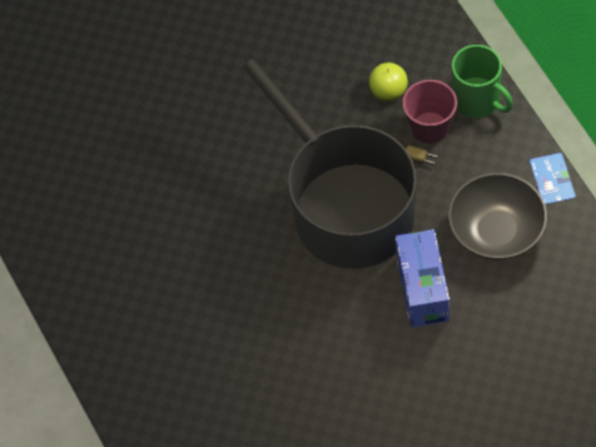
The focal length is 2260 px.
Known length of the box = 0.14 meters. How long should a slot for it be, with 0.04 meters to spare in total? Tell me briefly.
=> Going by the figure you gave, it's 0.18 meters.
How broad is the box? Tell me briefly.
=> 0.06 meters
